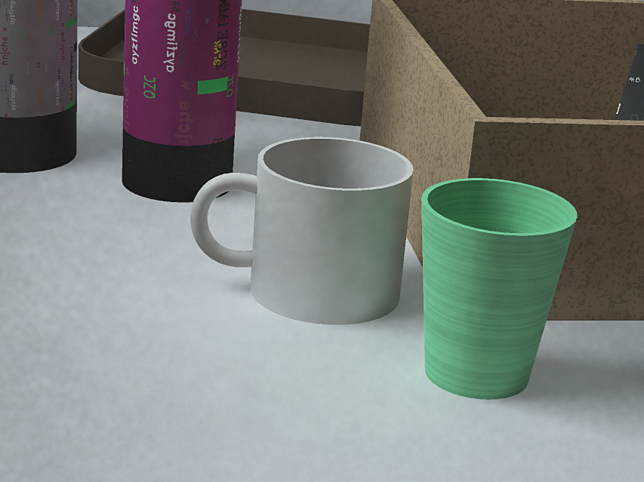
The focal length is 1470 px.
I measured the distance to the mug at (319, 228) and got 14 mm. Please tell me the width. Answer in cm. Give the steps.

14 mm can't be right, so I'll go by the picture.
Depth ≈ 83.3 cm
Edges: (190, 216), (405, 239)
Apparent size = sqrt((405 - 190)^2 + (239 - 216)^2) = 216 px
Actual size = depth * apparent size / focal length = 83.3 * 216 / 1470 = 12.2 cm
